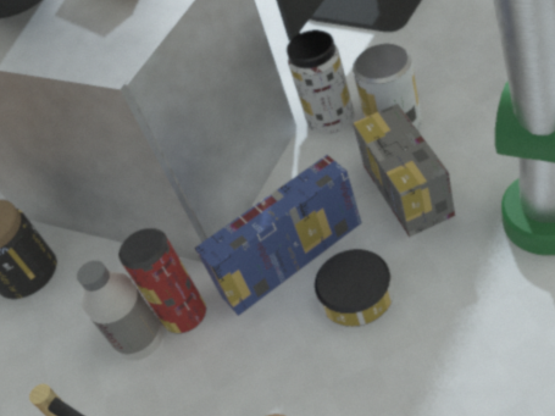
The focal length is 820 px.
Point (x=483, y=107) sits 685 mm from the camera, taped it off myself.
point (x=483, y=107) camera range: 685 mm
